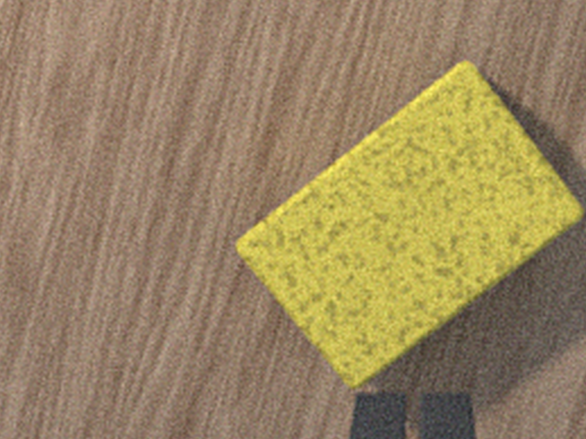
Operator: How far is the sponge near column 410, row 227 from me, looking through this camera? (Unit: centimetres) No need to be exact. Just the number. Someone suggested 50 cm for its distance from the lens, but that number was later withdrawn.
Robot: 46
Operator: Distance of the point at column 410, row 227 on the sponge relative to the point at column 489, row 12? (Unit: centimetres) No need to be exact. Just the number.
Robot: 9
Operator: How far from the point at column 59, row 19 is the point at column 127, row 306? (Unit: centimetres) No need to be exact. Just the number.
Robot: 11
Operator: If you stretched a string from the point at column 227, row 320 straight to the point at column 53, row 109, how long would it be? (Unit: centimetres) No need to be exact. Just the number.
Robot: 10
